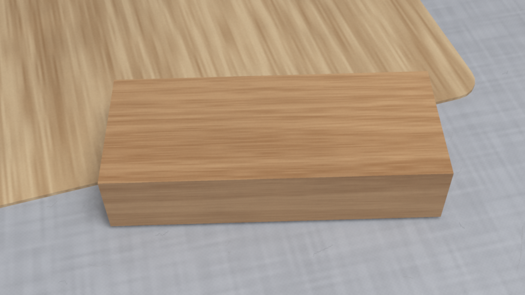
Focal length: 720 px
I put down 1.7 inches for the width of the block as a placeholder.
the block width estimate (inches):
2.1
